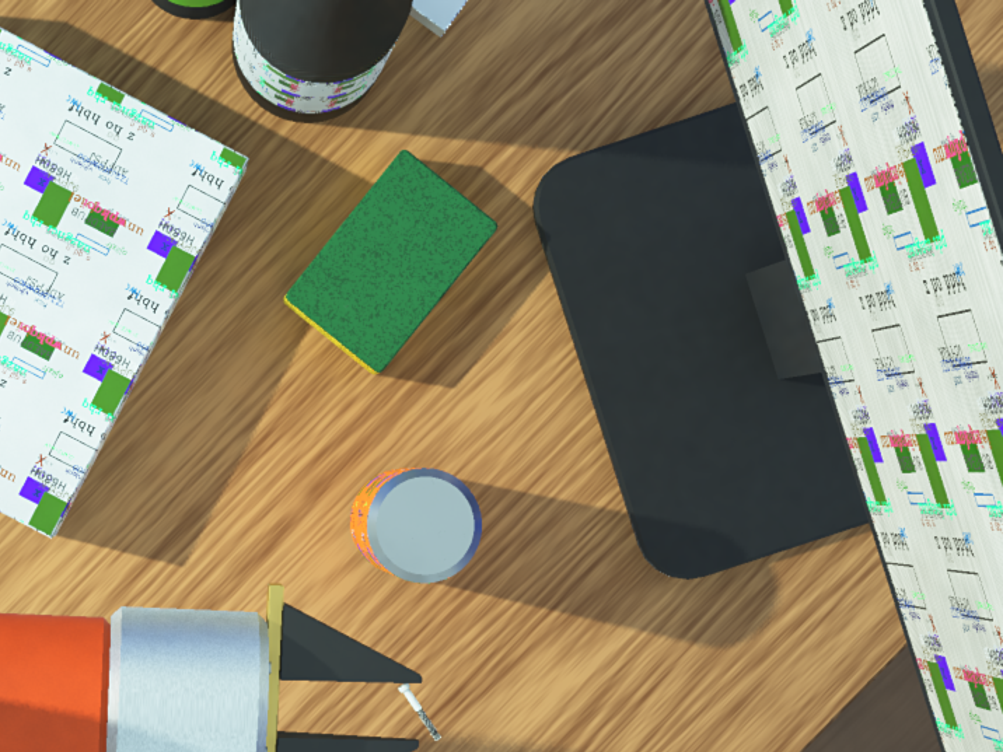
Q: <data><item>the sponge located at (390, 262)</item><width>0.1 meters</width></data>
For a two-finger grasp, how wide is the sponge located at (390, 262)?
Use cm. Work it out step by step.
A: Real span = 10.0 cm (as stated)
There's nothing to calculate: the width is 10.0 cm.
